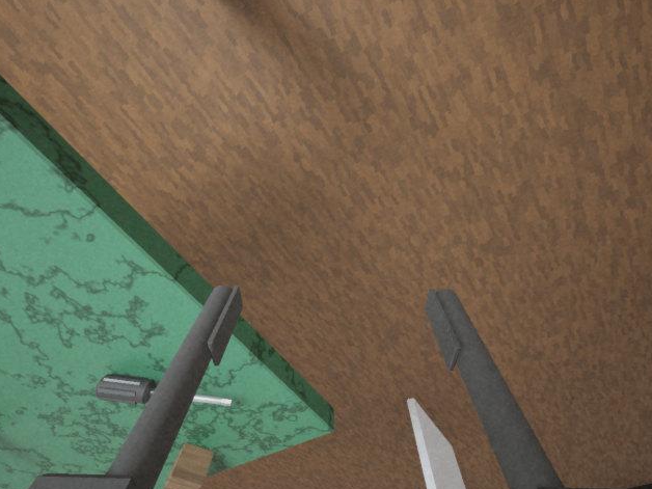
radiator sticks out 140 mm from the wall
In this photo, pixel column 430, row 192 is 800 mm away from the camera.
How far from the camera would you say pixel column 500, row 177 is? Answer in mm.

774 mm

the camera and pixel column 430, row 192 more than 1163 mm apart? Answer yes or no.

no

